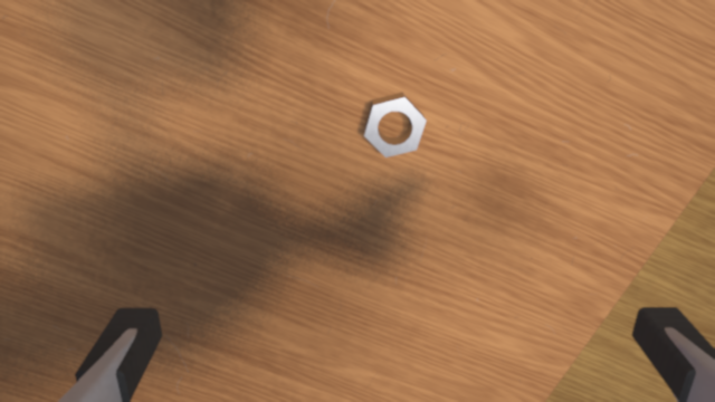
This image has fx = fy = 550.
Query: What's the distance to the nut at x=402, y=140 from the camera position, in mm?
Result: 261
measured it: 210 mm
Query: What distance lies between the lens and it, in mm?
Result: 210
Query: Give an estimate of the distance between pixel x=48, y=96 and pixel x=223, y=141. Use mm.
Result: 68
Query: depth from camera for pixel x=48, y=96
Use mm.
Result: 210
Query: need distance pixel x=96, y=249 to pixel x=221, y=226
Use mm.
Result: 56
